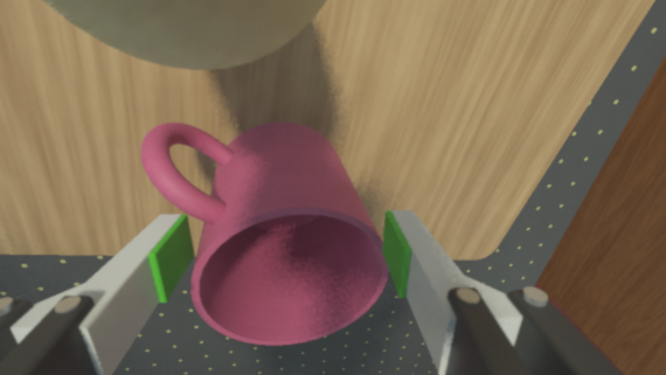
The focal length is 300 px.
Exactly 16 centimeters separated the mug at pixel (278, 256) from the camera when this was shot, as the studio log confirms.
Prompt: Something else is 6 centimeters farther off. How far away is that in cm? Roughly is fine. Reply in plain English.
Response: That would be 22 centimeters.

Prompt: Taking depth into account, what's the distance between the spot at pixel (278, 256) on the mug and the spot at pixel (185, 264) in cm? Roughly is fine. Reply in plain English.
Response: I get 7 centimeters.

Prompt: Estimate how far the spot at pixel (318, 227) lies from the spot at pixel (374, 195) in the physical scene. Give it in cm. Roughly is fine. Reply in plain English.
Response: I get 4 centimeters.

